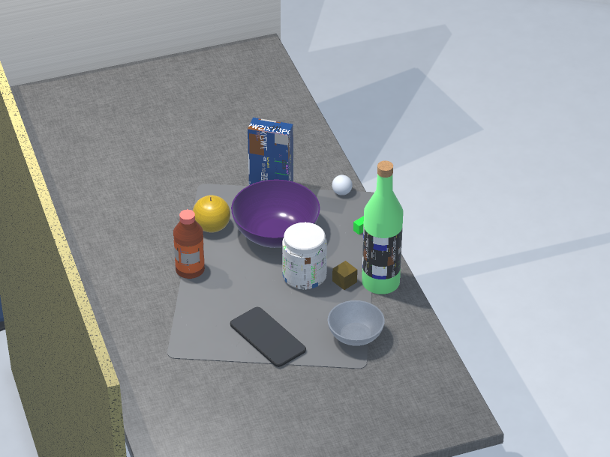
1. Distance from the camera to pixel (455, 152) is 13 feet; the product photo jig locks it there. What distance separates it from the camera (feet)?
13 feet
